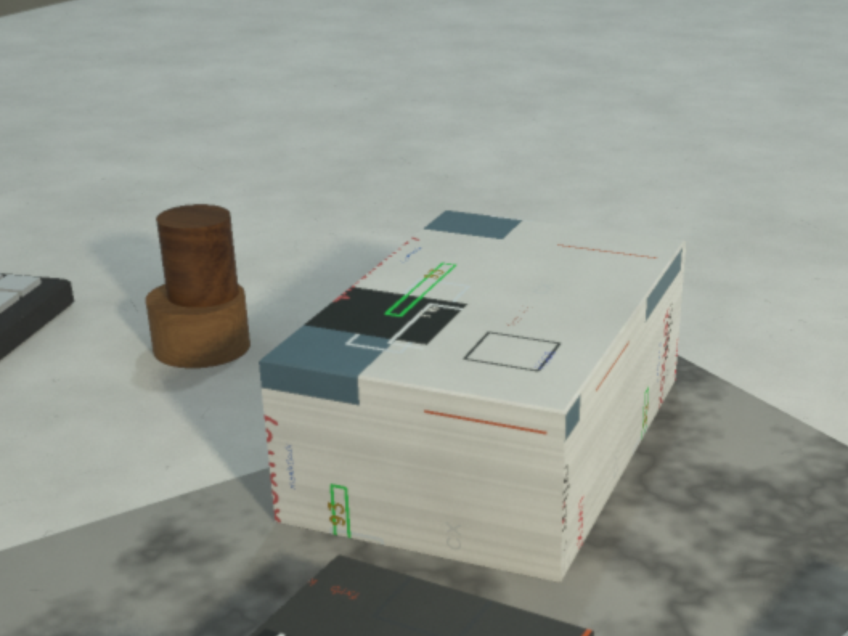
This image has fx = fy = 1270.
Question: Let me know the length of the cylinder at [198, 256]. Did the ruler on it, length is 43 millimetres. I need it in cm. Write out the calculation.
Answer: Physical size = 4.3 cm (your figure)
Answer: 4.3 cm
